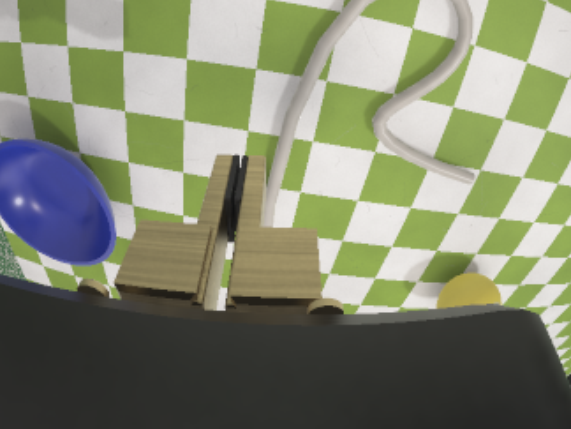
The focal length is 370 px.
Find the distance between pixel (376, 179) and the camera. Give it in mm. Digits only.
177
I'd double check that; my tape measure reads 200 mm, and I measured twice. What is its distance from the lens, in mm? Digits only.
200
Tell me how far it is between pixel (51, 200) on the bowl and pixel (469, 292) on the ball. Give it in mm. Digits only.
286
